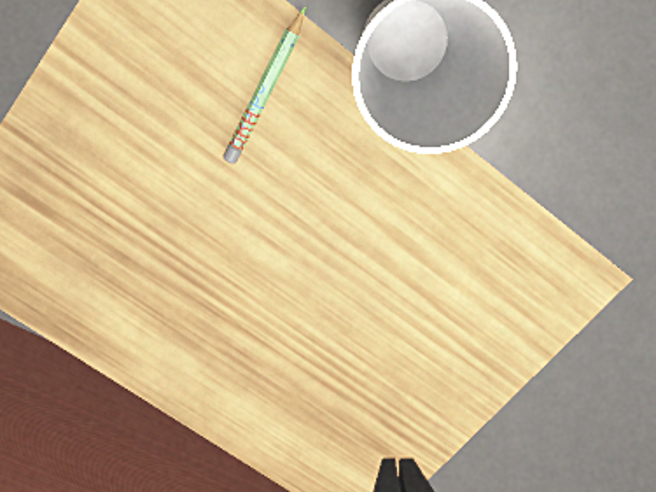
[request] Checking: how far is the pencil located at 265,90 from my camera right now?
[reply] 467 millimetres
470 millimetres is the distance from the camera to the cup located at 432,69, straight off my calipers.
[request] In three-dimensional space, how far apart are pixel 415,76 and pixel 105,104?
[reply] 184 millimetres
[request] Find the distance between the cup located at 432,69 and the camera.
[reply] 470 millimetres
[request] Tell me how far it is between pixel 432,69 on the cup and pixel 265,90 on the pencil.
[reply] 98 millimetres
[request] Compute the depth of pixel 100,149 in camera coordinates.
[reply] 488 millimetres
